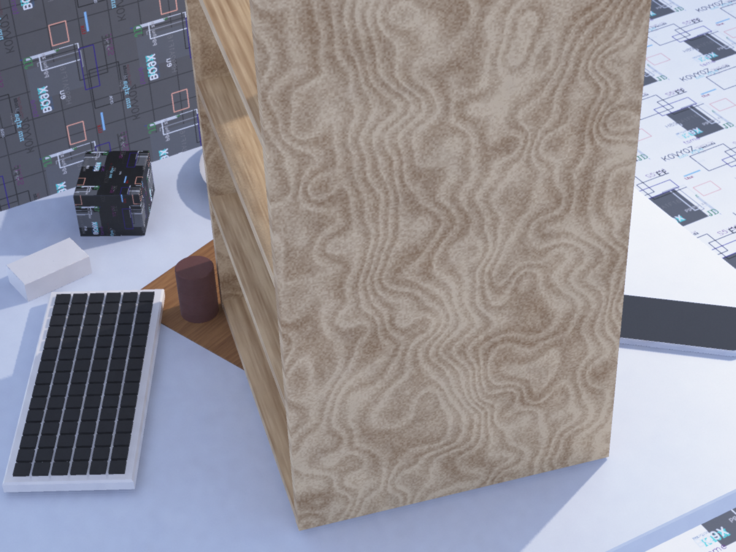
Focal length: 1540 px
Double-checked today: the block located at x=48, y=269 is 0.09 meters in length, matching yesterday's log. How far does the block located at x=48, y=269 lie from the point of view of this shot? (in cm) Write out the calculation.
Real size = 9.0 cm (as stated)
Edge pixels: (13, 285), (85, 253)
Apparent size = √((85 - 13)² + (285 - 253)²) = 79 px
Distance = focal length × real size / apparent size = 1540 × 9.0 / 79 = 175.4 cm
